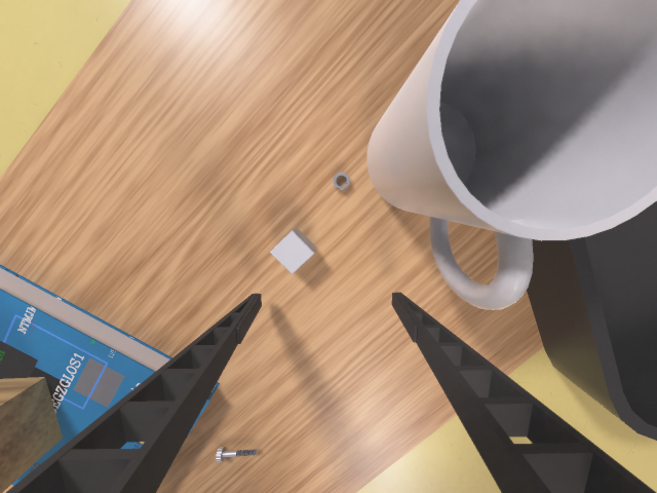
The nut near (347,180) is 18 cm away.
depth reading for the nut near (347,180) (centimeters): 18
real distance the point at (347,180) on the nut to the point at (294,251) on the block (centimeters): 5.9
